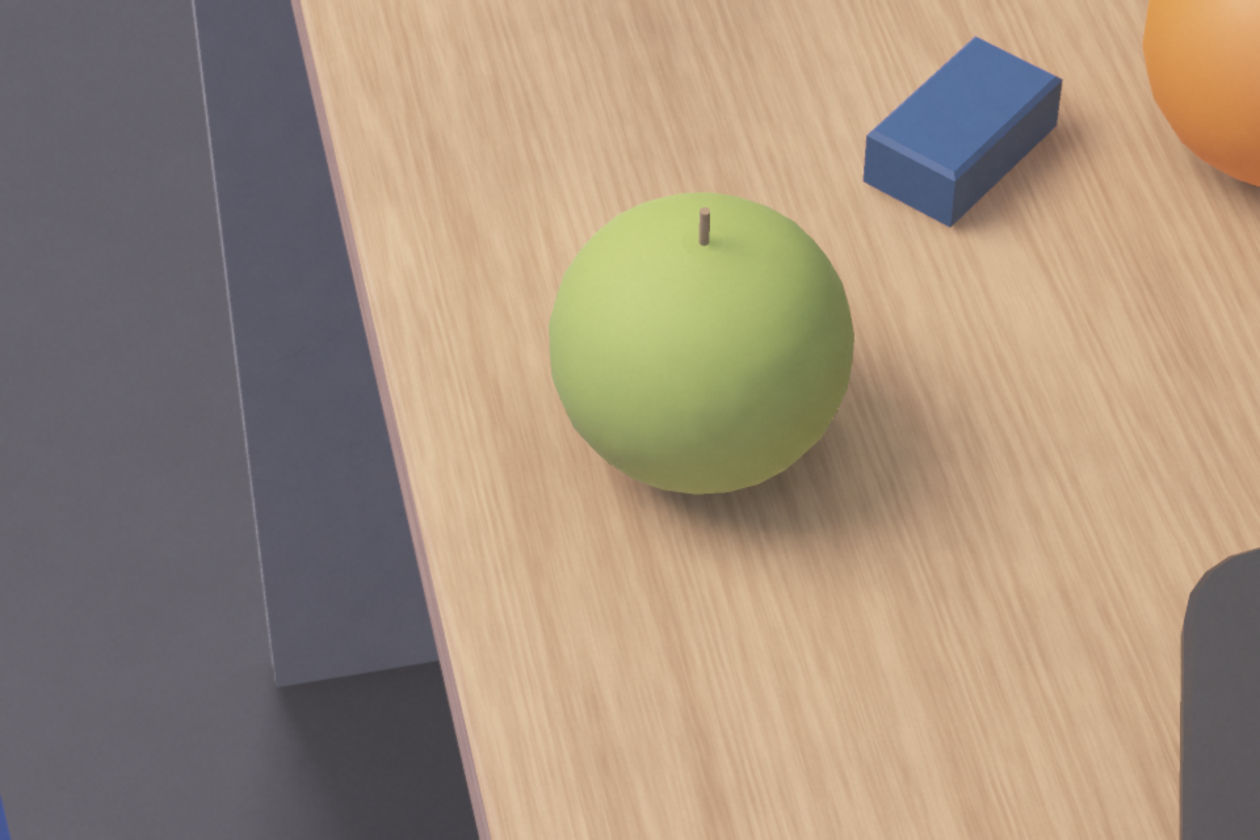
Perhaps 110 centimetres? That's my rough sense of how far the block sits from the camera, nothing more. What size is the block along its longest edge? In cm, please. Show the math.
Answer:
Distance from the camera ≈ 88.7 cm
Edge pixels: (893, 196), (1031, 63)
Span in the image = sqrt((1031 - 893)^2 + (196 - 63)^2) = 192 px
Focal length ≈ 3330 px
Actual span = distance from the camera * span in the image / focal length = 88.7 * 192 / 3330 = 5.1 cm
